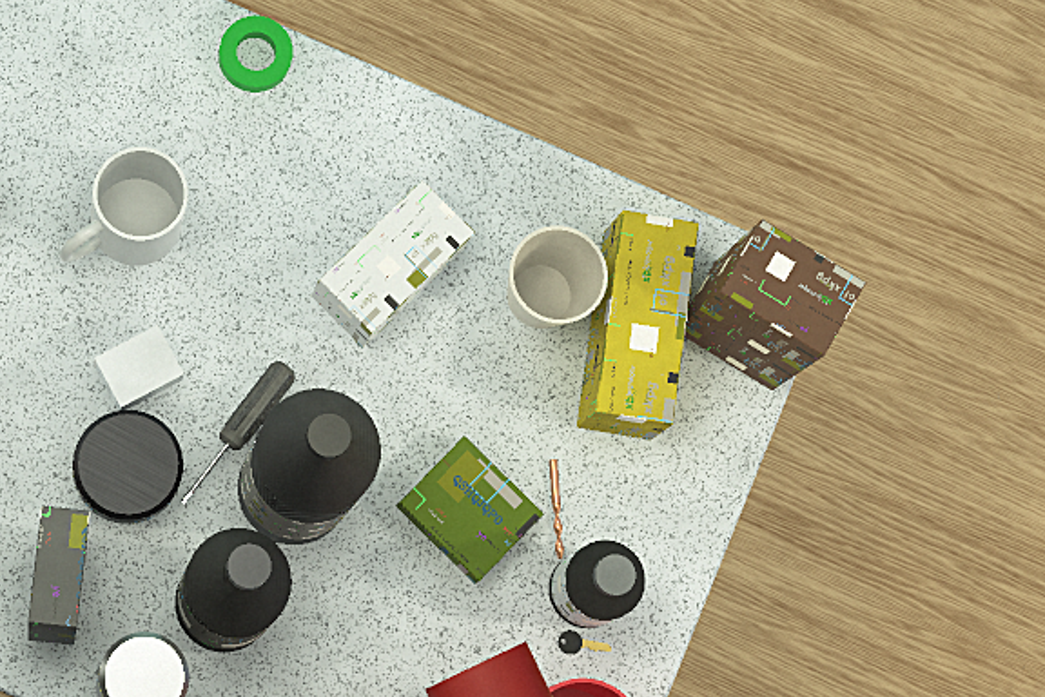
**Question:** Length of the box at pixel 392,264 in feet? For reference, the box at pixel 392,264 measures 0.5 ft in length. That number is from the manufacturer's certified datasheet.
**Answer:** 0.5 ft

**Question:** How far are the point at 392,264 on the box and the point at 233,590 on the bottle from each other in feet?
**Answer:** Roughly 1.4 ft

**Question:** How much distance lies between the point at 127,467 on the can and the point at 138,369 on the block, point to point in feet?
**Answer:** Roughly 0.3 ft

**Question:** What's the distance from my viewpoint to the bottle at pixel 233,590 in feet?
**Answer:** Roughly 9.1 ft

